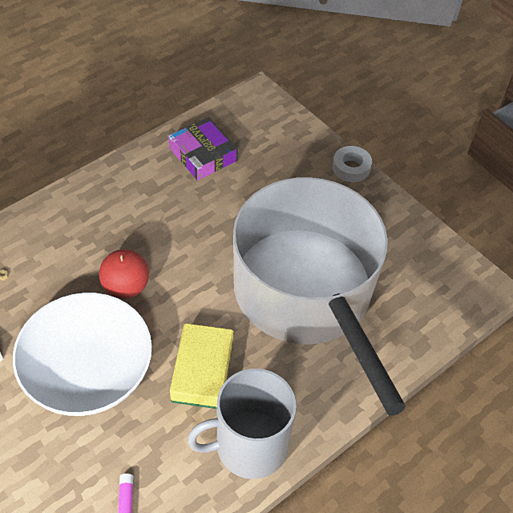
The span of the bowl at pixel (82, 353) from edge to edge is 0.17 m.
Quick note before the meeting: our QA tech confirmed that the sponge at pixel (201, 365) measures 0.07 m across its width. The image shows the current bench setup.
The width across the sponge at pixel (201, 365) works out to 0.07 m.
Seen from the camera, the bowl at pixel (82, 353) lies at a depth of 1.08 m.
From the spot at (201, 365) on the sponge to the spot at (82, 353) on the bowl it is 0.17 m.
